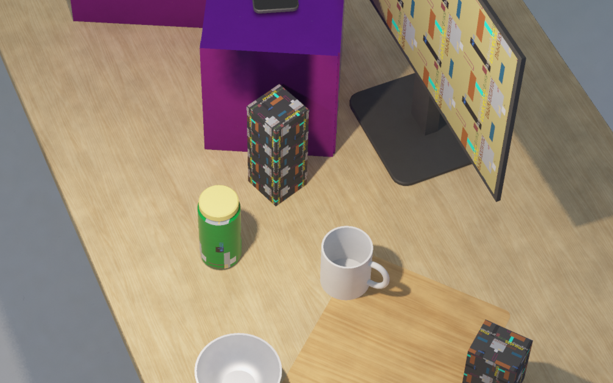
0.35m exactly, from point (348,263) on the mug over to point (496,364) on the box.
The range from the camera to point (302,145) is 2.85m.
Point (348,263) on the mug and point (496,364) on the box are 0.35m apart.
